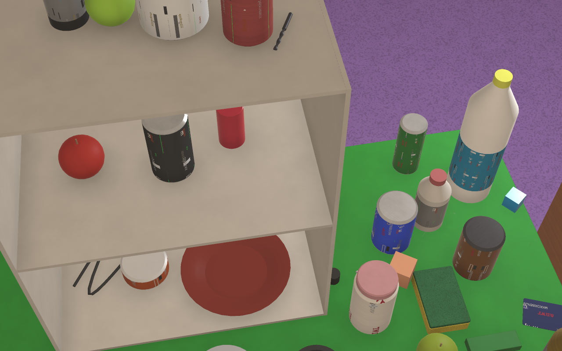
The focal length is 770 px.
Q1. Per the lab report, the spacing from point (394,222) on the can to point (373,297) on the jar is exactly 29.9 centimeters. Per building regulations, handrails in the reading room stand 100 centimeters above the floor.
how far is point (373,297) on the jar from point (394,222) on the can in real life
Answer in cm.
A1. 29.9 centimeters

